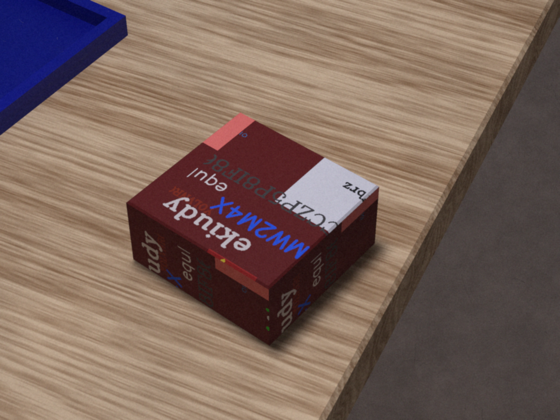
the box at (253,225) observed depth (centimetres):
44.5
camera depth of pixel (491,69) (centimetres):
56.1
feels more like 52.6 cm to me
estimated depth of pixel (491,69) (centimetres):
56.1
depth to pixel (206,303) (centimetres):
45.9
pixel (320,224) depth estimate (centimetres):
44.5
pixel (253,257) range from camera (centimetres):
43.4
